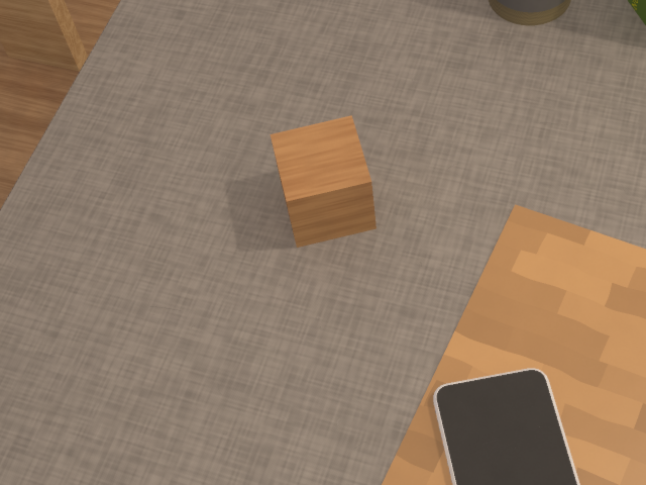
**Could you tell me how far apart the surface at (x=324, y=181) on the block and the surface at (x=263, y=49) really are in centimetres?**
19.5 cm

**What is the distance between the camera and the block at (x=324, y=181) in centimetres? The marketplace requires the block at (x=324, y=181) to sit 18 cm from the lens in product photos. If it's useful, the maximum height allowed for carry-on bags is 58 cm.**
71.2 cm

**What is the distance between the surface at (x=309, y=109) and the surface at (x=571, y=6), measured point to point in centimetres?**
23.1 cm

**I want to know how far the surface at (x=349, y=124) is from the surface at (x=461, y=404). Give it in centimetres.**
20.8 cm

